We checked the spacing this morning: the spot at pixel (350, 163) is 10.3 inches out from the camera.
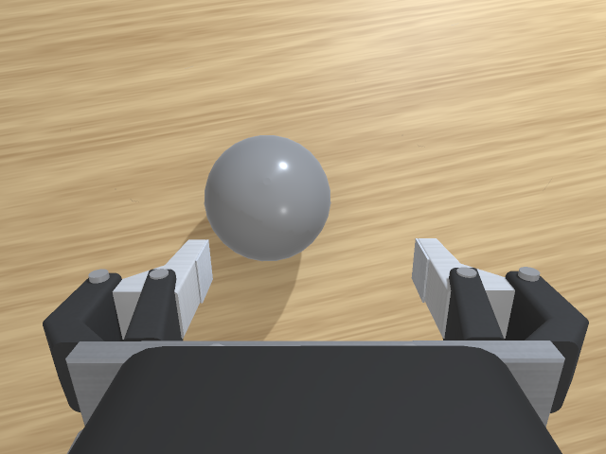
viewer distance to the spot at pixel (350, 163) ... 10.3 inches
